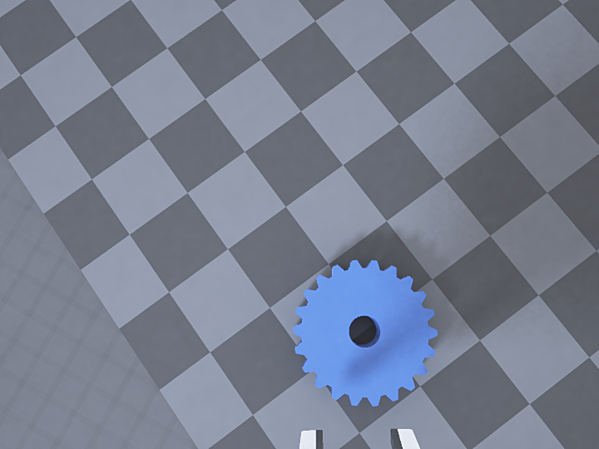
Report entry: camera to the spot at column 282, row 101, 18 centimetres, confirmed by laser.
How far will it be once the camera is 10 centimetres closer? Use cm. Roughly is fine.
That comes to 8 centimetres.
